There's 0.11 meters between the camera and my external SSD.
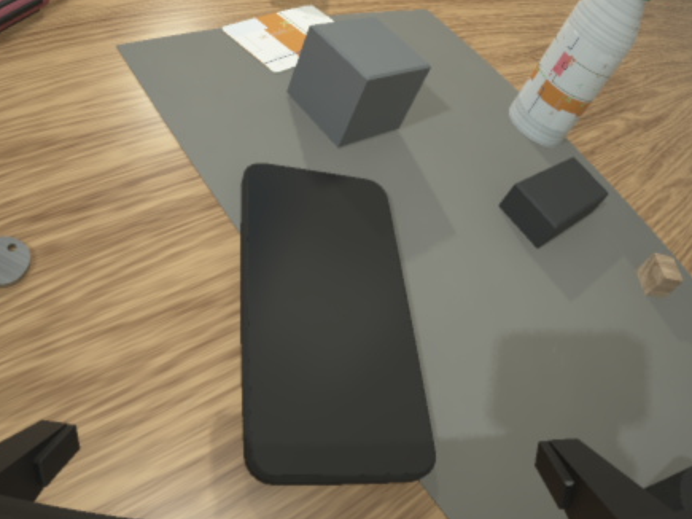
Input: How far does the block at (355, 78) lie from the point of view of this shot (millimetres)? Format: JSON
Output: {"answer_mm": 273}
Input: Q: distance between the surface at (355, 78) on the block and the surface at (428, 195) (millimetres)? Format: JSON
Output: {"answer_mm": 75}
